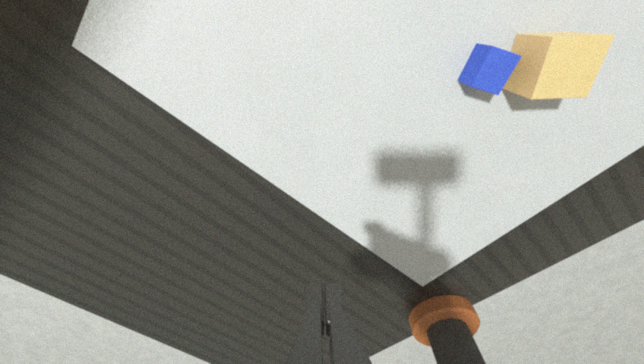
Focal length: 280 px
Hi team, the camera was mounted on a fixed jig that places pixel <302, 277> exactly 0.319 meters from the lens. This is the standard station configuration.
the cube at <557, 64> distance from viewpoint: 0.17 meters.
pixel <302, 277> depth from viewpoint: 0.319 meters.
